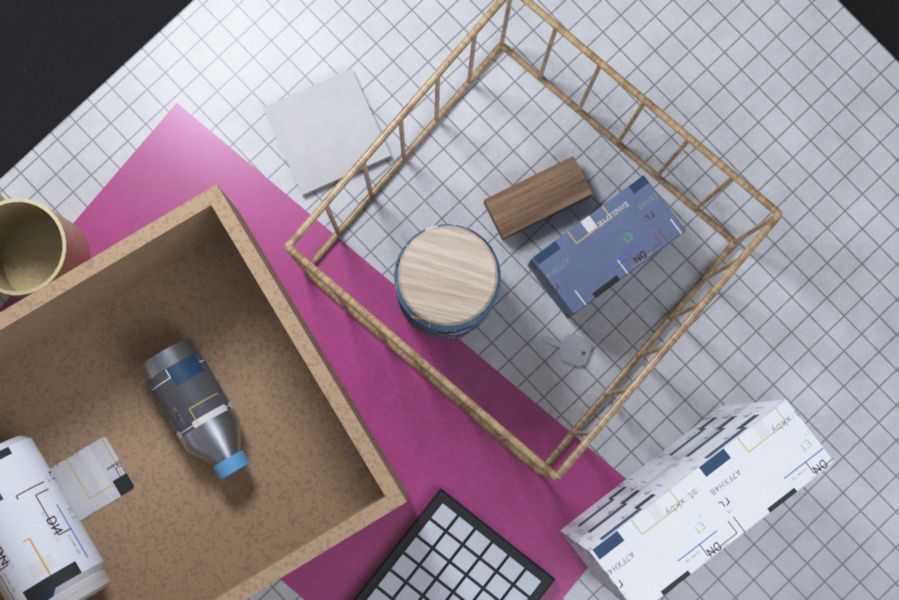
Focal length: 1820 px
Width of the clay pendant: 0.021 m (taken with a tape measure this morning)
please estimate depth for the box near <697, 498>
1.3 m
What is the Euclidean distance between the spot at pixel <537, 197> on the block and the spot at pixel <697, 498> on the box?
0.4 m
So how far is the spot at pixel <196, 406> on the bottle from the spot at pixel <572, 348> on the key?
0.3 m
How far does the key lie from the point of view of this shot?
1.6 m
